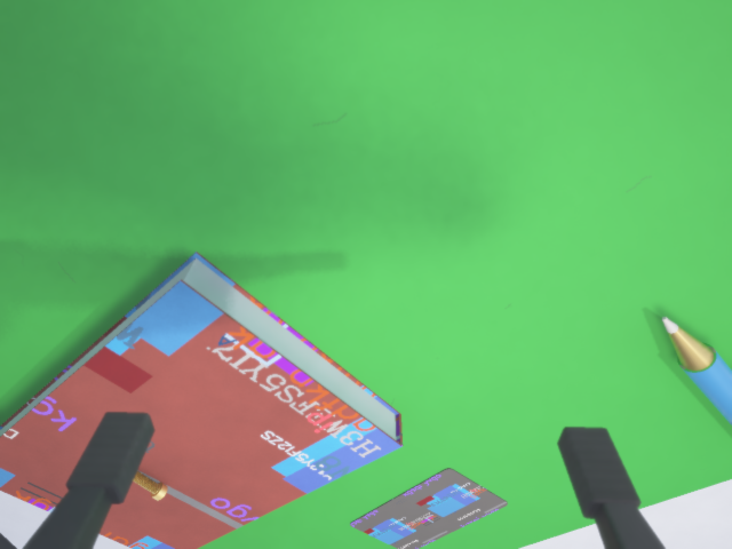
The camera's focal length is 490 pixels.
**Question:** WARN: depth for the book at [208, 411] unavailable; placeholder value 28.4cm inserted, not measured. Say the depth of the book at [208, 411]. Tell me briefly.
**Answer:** About 21.8cm from the camera.

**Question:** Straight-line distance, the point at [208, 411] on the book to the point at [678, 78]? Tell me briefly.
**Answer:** It's about 21.8cm.

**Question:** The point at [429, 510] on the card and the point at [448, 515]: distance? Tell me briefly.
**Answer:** About 1.3cm, straight-line.

